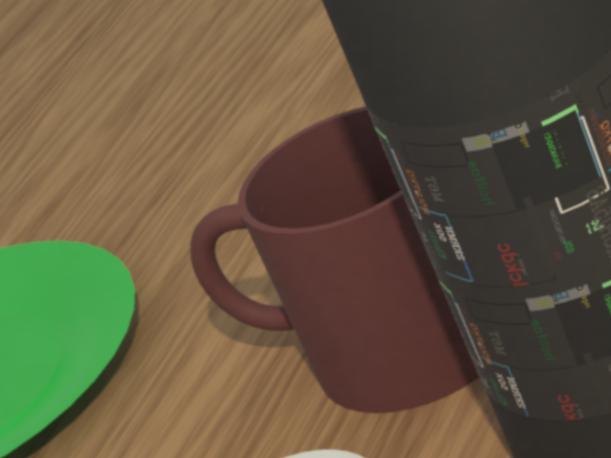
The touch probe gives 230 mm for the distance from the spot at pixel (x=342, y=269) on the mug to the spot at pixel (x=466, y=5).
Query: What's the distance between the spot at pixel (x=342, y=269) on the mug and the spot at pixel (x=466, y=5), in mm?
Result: 230 mm.
